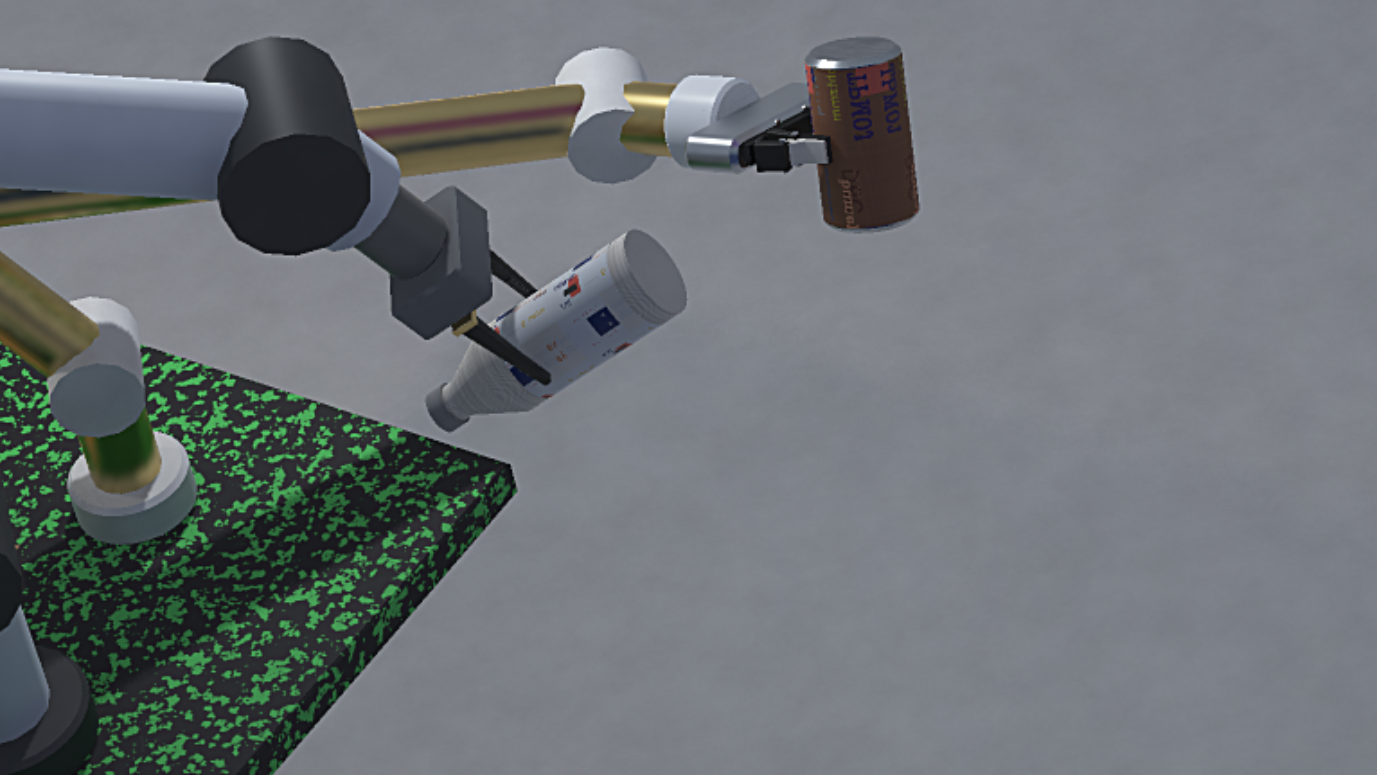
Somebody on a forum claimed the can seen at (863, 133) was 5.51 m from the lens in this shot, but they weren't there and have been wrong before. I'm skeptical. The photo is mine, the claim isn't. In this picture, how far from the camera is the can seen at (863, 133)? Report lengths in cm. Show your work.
Actual size ≈ 13.1 cm
Endpoints: (851, 38), (873, 230)
Size in the image = √((873 - 851)² + (230 - 38)²) = 193 px
Focal length ≈ 6110 px
Depth = focal length × actual size / size in the image = 6110 × 13.1 / 193 = 414.7 cm
